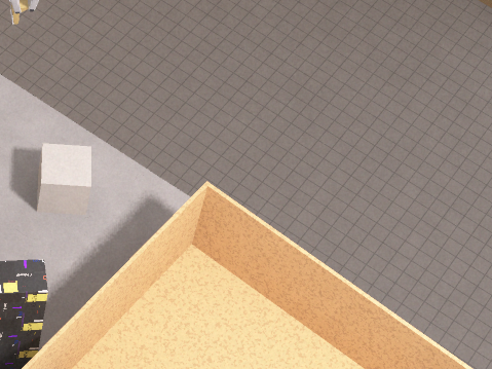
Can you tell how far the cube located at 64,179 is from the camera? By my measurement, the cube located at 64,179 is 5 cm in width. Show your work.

True size = 5.0 cm (given)
Endpoints: (38, 177), (90, 180)
Size in the image = sqrt((90 - 38)**2 + (180 - 177)**2) = 52 px
Focal length ~ 1720 px
Distance from the camera = focal length * true size / size in the image = 1720 * 5.0 / 52 = 165.4 cm
